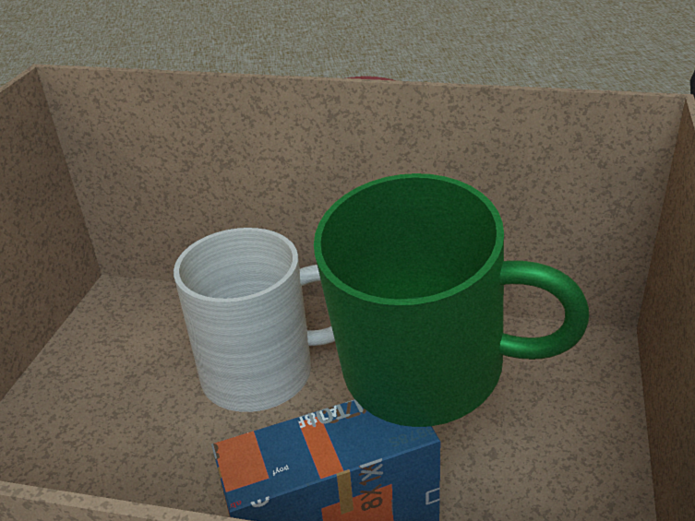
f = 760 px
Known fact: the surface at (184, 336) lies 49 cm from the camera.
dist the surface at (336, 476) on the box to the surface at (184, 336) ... 21.1 cm
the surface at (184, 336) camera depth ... 49 cm
